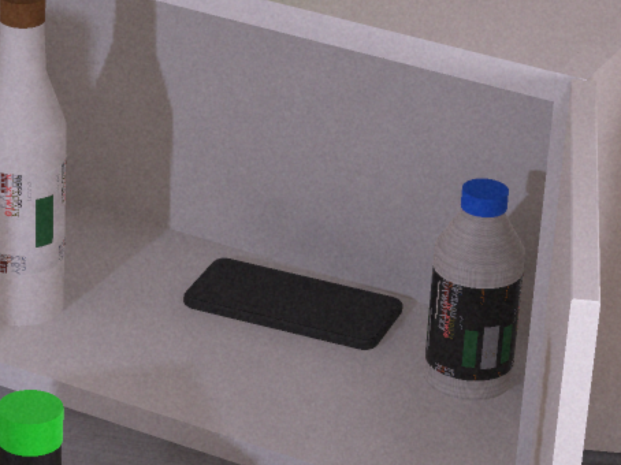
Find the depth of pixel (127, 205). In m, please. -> about 2.04 m
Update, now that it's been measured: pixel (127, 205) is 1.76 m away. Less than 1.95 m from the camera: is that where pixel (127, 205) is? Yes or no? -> yes
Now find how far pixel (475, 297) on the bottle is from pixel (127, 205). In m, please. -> about 0.29 m
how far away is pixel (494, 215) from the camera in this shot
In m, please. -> about 1.55 m
